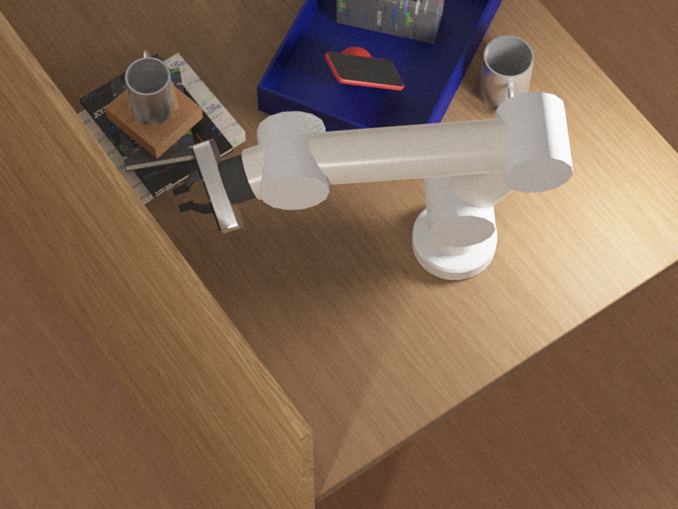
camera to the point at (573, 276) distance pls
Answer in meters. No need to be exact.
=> 3.2 meters.
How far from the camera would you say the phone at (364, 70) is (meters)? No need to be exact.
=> 3.3 meters.
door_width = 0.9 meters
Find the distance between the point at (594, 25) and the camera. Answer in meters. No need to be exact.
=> 4.4 meters.
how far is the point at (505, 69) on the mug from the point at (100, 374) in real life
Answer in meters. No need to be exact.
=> 1.2 meters.
